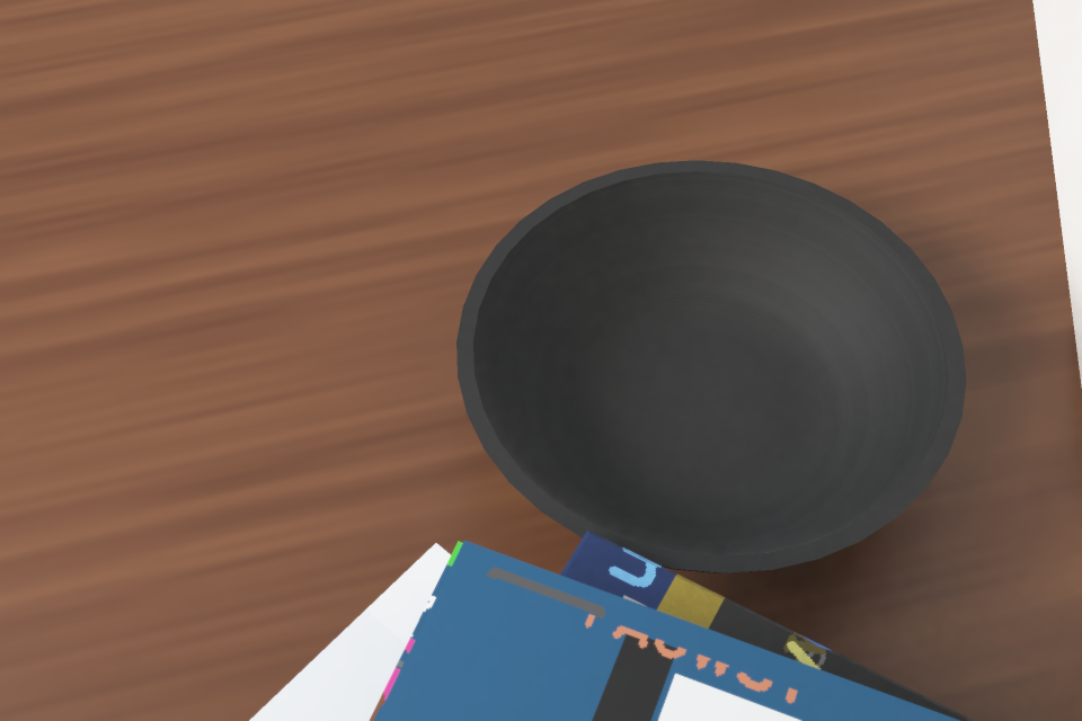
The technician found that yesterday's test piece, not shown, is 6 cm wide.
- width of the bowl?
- 8.9 cm
